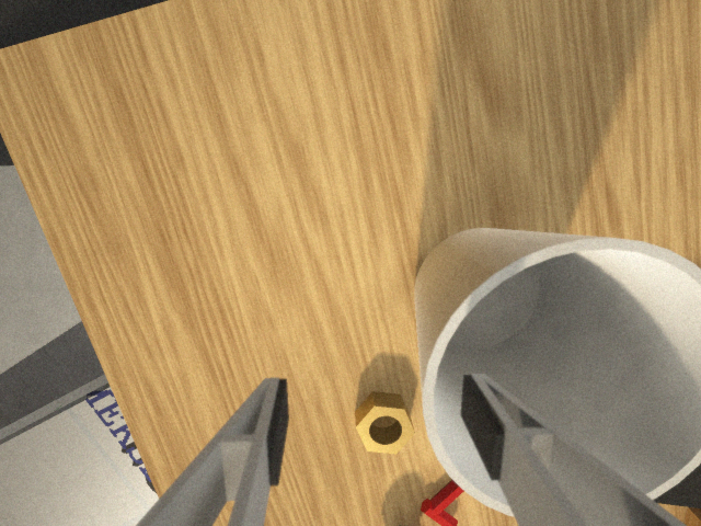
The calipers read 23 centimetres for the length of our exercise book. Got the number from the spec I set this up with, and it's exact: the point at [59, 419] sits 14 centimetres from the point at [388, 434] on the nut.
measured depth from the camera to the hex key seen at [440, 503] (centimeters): 19
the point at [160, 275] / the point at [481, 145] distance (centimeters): 13
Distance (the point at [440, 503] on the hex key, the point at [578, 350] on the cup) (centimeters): 9
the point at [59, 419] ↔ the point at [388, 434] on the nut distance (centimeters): 14
